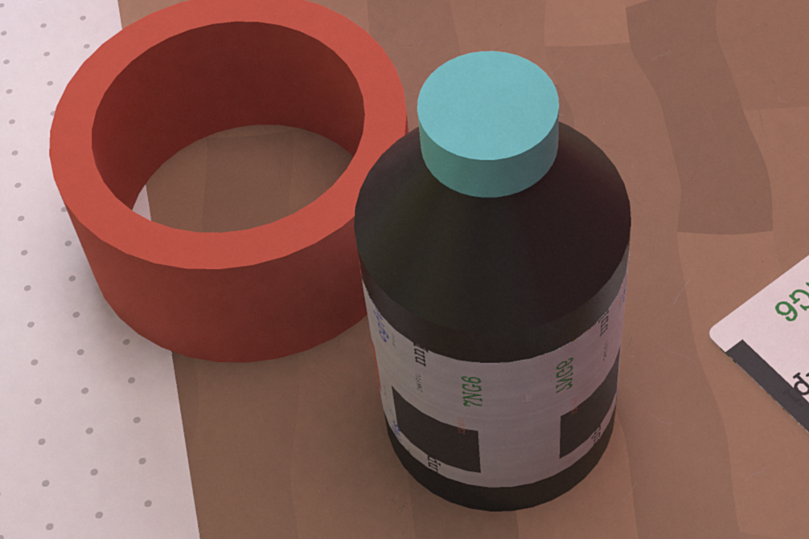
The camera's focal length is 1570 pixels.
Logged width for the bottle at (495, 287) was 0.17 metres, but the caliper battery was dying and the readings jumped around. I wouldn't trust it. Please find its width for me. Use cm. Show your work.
Distance ~ 36.3 cm
Endpoints: (361, 272), (626, 291)
Size in pixels = sqrt((626 - 361)**2 + (291 - 272)**2) = 266 px
Actual size = distance * size in pixels / focal length = 36.3 * 266 / 1570 = 6.2 cm
